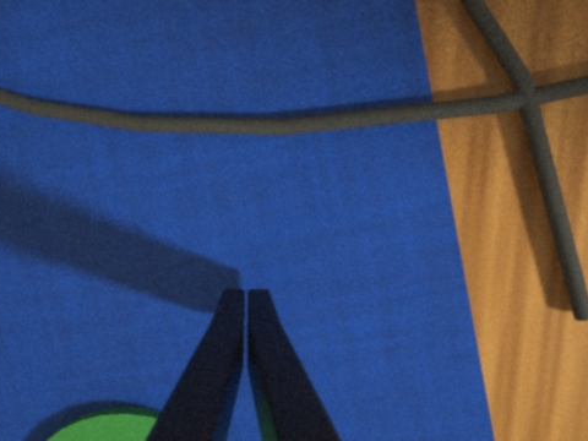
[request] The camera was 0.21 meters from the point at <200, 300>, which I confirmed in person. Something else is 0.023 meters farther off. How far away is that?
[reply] 0.233 meters
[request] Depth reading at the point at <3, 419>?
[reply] 0.228 meters
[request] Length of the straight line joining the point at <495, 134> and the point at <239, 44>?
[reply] 0.097 meters
